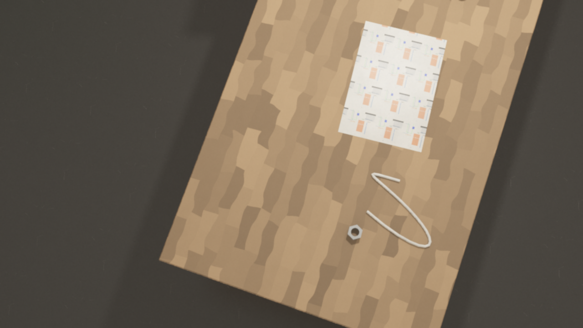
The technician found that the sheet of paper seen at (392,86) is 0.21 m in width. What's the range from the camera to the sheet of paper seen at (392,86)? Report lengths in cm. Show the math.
Actual size = 21.0 cm, as given
Edge pixels: (352, 76), (433, 96)
Size in pixels = sqrt((433 - 352)^2 + (96 - 76)^2) = 83 px
Focal length: about 890 px
Depth = focal length * actual size / size in pixels = 890 * 21.0 / 83 = 225.2 cm
